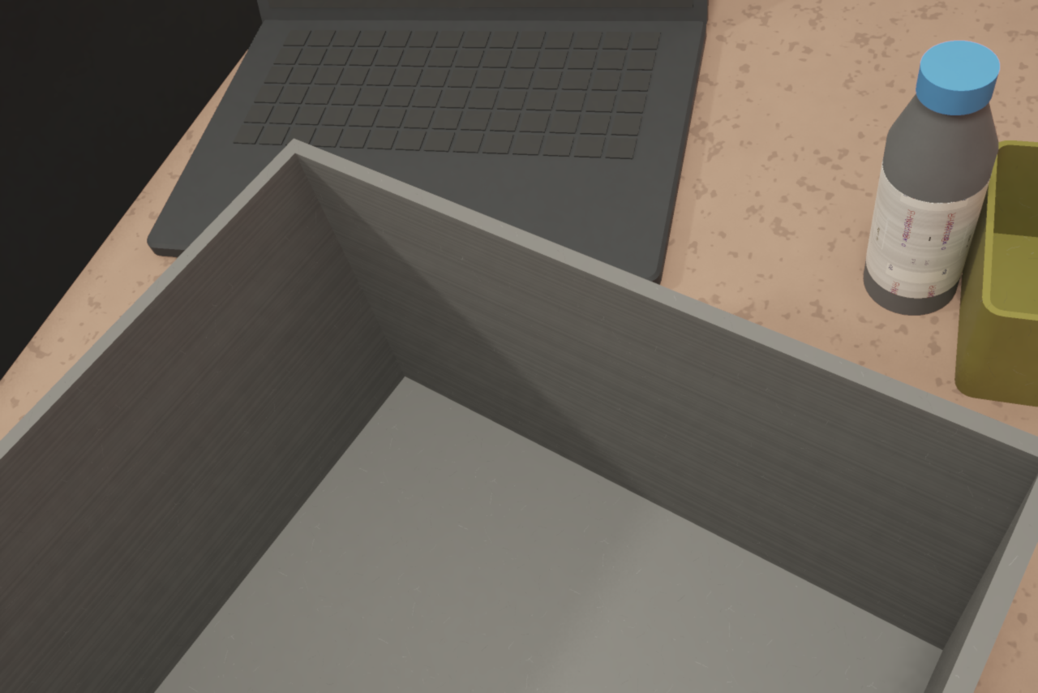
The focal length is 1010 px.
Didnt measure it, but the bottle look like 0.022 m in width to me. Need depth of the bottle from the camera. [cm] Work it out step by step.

Physical size ≈ 4.5 cm
Endpoints: (882, 162), (985, 192)
Size in the image = √((985 − 882)² + (192 − 162)²) = 107 px
Distance from the camera = focal length × physical size ÷ size in the image = 1010 × 4.5 ÷ 107 = 42.5 cm
